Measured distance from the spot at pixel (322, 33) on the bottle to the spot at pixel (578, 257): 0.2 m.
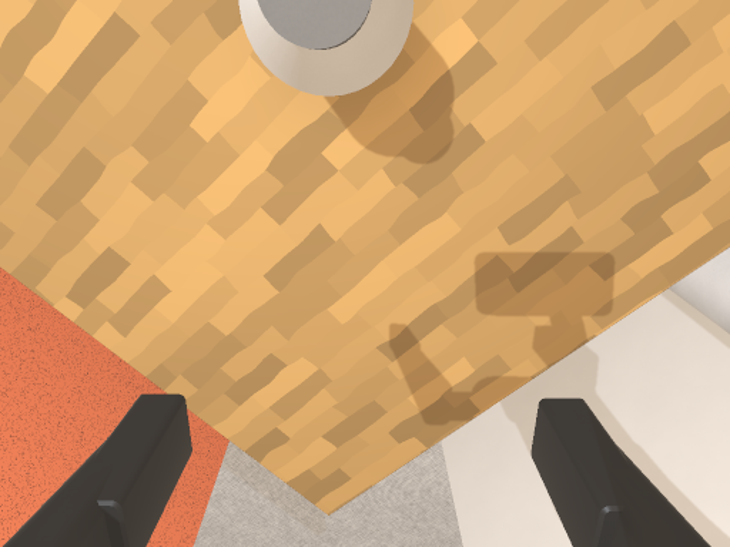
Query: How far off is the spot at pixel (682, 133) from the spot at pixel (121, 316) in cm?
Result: 29.8 cm.
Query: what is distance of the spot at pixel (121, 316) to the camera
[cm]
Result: 26.6 cm.
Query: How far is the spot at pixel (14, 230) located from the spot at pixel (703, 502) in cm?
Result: 47.2 cm.
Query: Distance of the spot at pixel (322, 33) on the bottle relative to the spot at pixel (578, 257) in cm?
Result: 20 cm.
